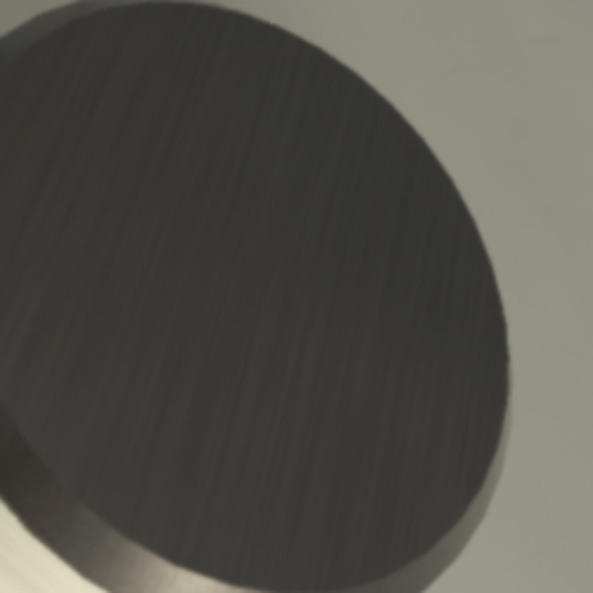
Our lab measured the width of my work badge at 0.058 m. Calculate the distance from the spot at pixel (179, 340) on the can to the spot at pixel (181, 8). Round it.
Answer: Around 0.05 m.
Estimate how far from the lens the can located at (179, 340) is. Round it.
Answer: Looks like 0.14 m.
